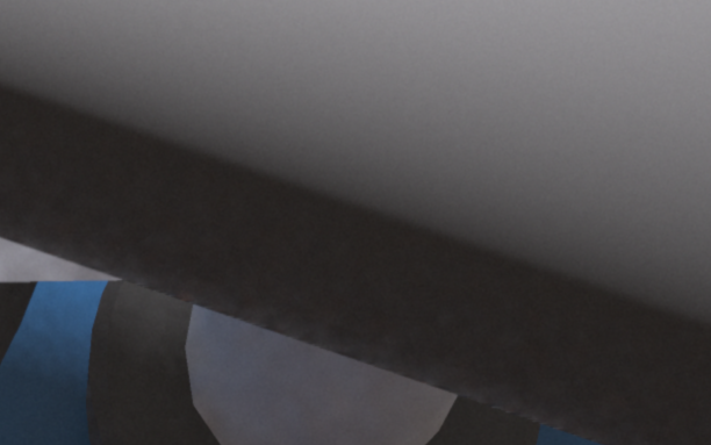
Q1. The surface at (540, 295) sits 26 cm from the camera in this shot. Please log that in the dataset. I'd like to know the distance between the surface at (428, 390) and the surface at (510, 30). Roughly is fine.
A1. Straight line: 34 cm.

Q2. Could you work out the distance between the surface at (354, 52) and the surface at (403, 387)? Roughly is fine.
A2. It comes to 32 cm.

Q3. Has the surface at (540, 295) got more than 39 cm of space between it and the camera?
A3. nope

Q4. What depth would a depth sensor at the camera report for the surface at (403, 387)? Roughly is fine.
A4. The depth is 57 cm.

